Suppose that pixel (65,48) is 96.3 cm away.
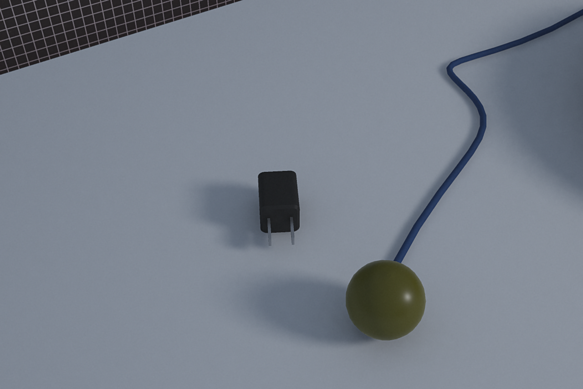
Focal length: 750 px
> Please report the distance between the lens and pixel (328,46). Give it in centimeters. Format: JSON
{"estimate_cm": 56.3}
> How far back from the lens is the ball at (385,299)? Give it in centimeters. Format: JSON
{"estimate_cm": 35.7}
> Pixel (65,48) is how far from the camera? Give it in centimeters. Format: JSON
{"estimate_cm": 96.3}
